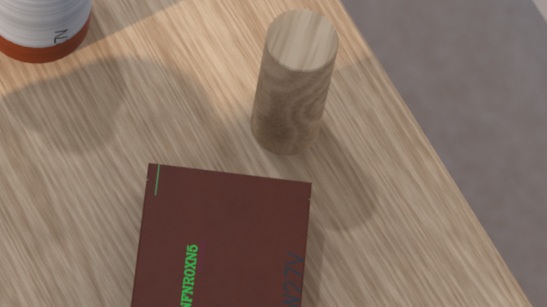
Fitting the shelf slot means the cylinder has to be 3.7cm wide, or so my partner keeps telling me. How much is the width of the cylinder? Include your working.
Distance from the camera ≈ 115.0 cm
Opposite edges: (258, 74), (327, 90)
Apparent size = √((327 - 258)² + (90 - 74)²) = 71 px
Focal length ≈ 2640 px
Real size = distance from the camera · apparent size / focal length = 115.0 · 71 / 2640 = 3.1 cm
